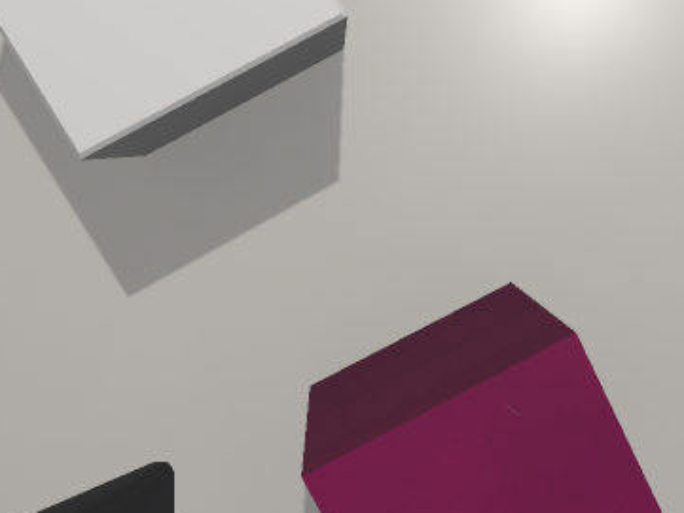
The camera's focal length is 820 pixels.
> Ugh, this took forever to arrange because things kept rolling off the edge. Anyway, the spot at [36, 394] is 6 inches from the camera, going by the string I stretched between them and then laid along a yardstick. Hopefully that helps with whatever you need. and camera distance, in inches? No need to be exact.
6 inches.
